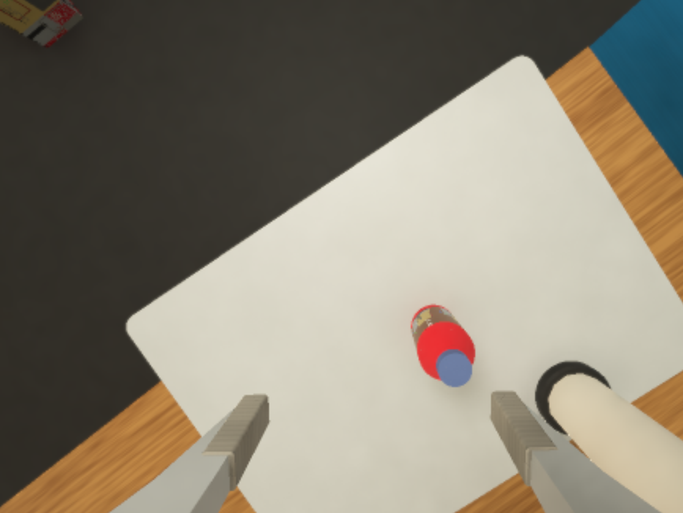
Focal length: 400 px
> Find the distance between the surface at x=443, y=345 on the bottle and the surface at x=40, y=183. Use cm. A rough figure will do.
142 centimeters
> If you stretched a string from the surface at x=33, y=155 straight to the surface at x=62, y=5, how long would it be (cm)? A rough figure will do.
43 centimeters
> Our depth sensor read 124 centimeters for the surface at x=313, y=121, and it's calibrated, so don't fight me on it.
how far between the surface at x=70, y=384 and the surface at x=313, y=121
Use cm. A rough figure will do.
113 centimeters
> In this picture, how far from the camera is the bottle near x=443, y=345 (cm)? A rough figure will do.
37 centimeters
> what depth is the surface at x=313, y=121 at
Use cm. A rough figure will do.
124 centimeters
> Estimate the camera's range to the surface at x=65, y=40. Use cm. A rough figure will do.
131 centimeters
